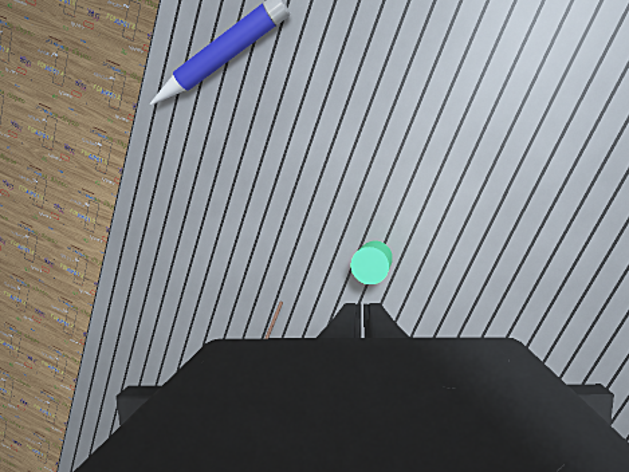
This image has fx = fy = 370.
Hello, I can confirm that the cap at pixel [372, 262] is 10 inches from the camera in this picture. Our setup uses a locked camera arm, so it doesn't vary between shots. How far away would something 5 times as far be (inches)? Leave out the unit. 50
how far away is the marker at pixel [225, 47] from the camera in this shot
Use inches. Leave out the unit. 11
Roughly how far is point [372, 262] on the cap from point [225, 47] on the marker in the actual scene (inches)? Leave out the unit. 7.2
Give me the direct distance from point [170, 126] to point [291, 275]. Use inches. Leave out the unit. 6
